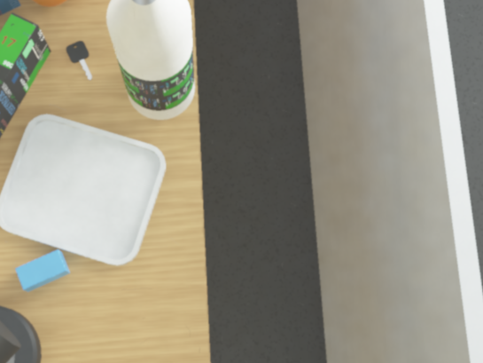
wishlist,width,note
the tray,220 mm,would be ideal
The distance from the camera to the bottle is 870 mm.
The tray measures 186 mm across.
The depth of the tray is 1075 mm.
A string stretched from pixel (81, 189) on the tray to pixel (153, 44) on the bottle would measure 282 mm.
